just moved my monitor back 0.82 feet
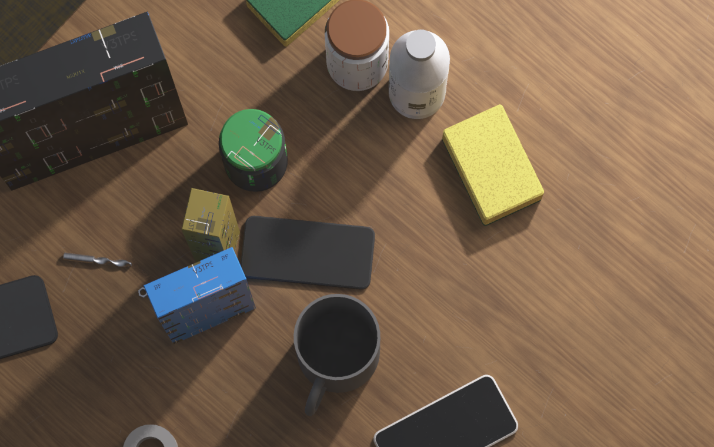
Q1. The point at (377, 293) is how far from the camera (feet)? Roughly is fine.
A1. 8

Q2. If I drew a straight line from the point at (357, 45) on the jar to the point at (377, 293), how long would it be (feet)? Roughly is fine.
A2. 1

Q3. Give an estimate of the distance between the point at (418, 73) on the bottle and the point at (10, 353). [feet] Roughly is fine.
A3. 2

